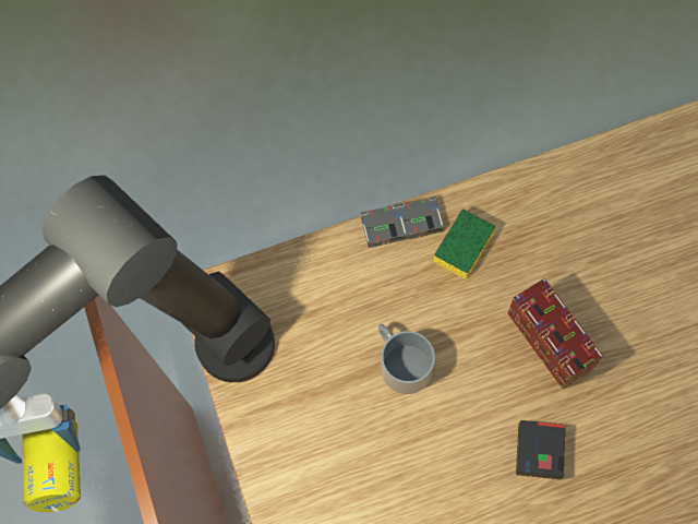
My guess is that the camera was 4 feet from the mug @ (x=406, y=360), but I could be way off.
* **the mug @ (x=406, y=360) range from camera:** 6 feet
